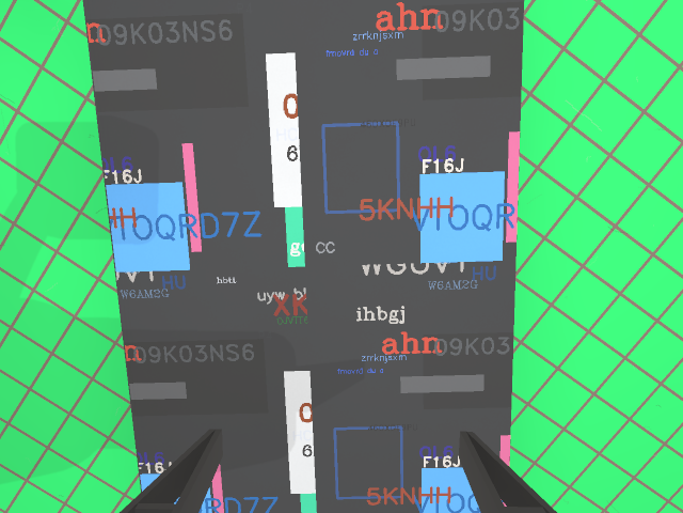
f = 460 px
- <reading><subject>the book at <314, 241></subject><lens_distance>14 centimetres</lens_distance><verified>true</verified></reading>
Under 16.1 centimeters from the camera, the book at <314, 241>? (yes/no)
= yes
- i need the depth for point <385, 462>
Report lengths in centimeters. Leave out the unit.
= 15.2
